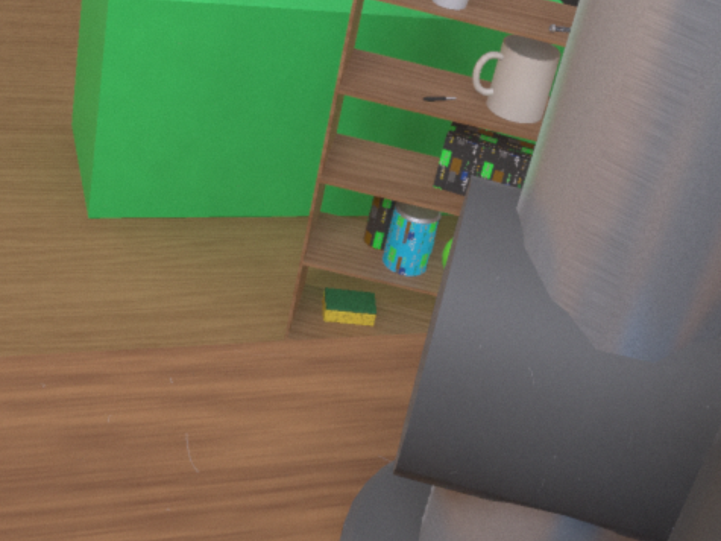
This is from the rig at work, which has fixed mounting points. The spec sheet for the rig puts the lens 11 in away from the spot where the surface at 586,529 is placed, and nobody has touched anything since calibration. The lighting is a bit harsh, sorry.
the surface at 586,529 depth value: 11 in
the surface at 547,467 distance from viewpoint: 10.2 in
